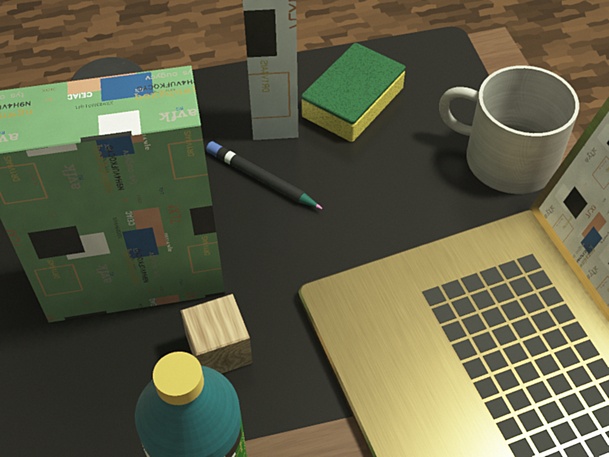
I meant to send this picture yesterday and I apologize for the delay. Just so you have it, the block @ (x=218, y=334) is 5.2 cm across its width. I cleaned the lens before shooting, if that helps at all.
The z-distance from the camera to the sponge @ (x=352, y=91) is 98.7 cm.
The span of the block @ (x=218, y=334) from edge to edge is 5.2 cm.
